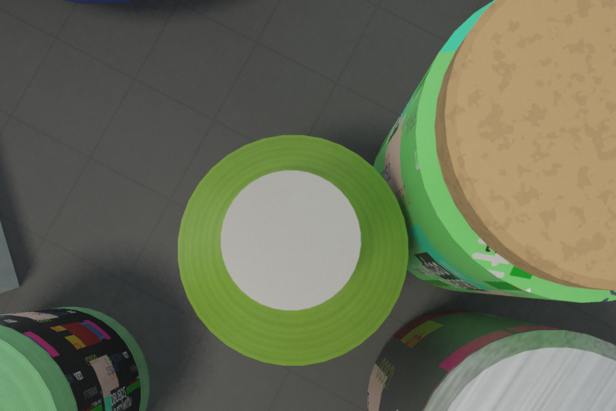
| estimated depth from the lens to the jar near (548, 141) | 14cm. |
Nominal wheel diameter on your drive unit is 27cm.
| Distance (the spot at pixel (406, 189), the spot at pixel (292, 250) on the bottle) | 6cm. |
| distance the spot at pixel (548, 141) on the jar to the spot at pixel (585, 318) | 16cm. |
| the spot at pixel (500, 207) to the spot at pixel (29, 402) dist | 13cm. |
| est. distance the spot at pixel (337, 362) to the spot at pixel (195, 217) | 12cm. |
